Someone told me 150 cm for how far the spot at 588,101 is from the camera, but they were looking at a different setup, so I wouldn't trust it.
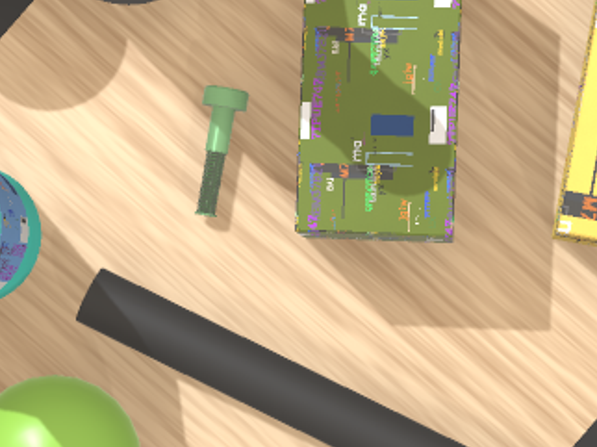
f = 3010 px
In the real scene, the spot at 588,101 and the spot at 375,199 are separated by 9 cm, point to point.
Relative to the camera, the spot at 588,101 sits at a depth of 119 cm.
